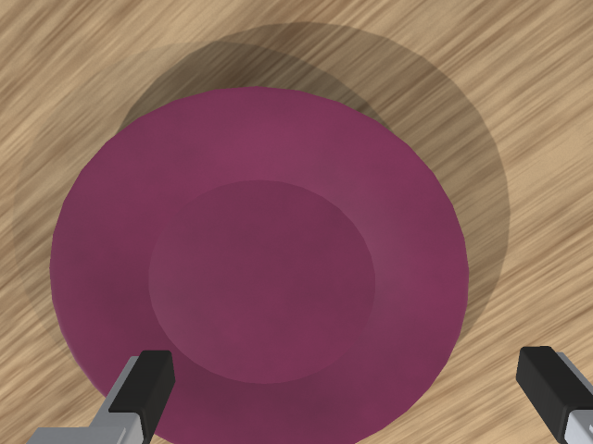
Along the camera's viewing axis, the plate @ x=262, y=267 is 27.9 cm out.
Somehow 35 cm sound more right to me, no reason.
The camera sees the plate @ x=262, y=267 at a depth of 27.9 cm.
